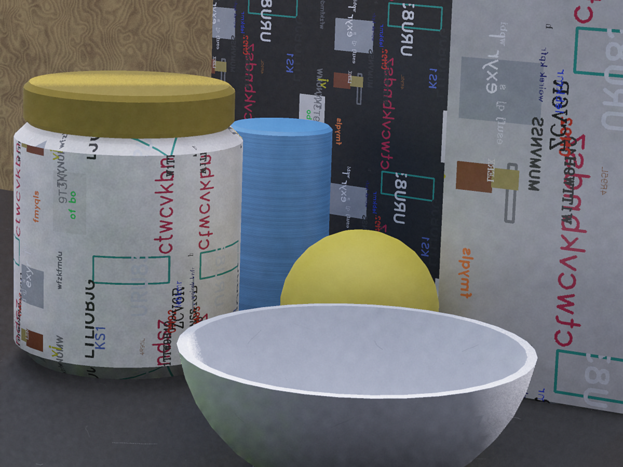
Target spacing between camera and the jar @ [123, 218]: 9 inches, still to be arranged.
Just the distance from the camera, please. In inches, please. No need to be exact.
roughly 26 inches
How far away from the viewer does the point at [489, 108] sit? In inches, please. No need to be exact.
roughly 26 inches
